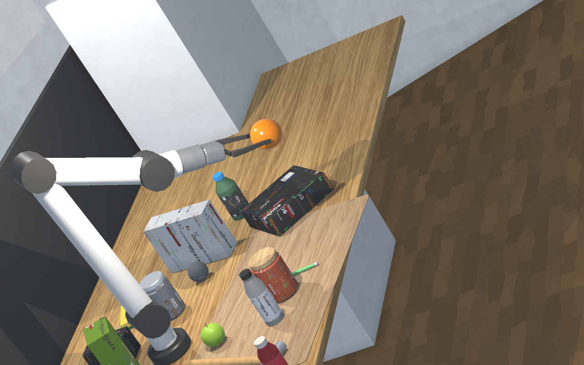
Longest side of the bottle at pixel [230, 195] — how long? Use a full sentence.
The longest visible dimension of the bottle at pixel [230, 195] is 0.13 meters.
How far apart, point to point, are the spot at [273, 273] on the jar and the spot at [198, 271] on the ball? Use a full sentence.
The straight-line distance between the spot at [273, 273] on the jar and the spot at [198, 271] on the ball is 0.39 meters.
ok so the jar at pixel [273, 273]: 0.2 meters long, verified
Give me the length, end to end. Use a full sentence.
The span of the jar at pixel [273, 273] along its longest direction is 0.2 meters.
